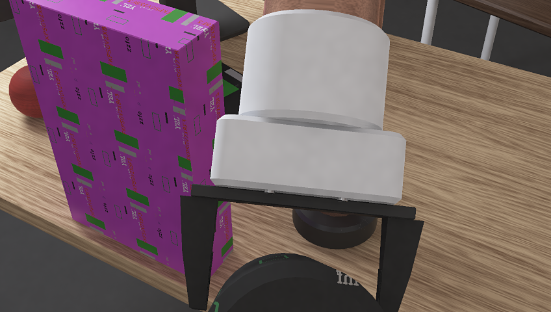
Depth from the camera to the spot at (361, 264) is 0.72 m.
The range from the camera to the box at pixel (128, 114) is 0.59 m.
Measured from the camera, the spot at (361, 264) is 0.72 m away.
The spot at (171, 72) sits 0.53 m from the camera.
